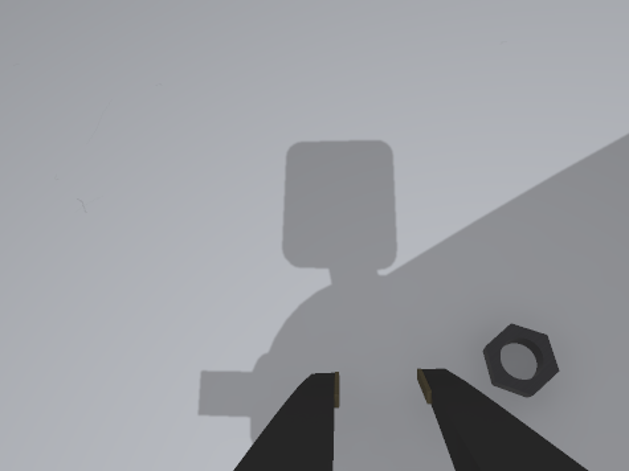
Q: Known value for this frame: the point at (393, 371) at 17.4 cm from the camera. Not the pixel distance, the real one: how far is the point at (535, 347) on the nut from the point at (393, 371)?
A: 5.3 cm
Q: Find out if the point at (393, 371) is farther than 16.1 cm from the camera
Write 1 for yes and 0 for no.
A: 1
